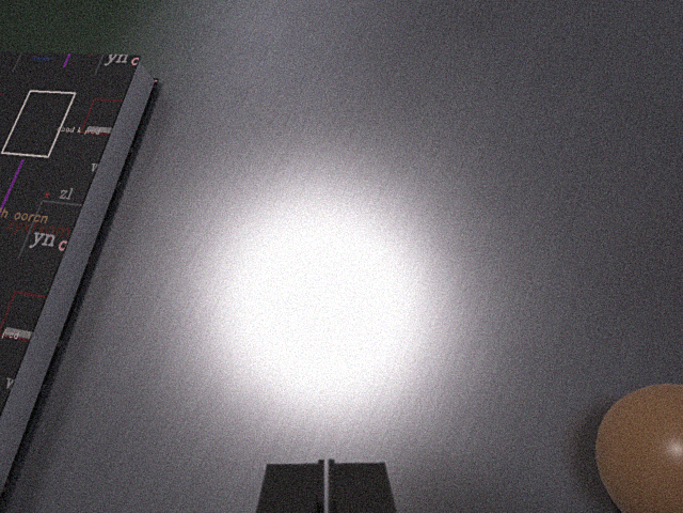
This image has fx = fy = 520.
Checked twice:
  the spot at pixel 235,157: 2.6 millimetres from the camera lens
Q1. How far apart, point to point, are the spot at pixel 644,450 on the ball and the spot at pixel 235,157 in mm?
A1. Approx. 214 millimetres

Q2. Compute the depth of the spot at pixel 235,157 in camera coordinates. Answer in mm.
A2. It looks closer to 269 millimetres, so I'd double-check that 2.6 millimetres.

